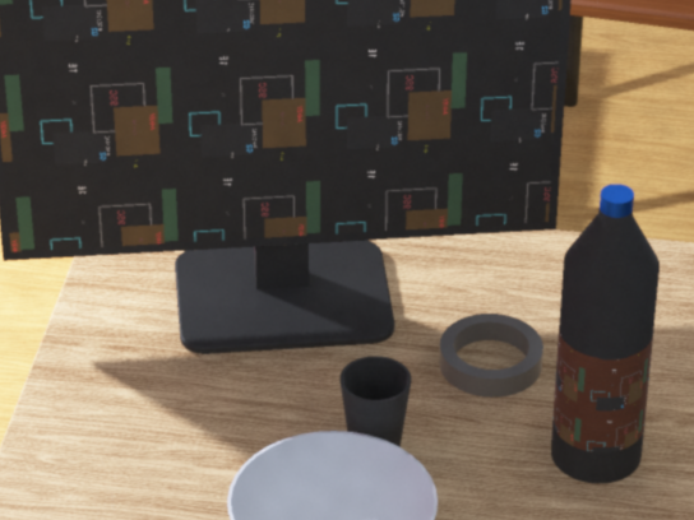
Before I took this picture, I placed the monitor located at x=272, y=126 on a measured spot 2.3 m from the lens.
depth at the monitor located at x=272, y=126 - 2.3 m.
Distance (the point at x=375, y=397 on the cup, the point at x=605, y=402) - 0.2 m.
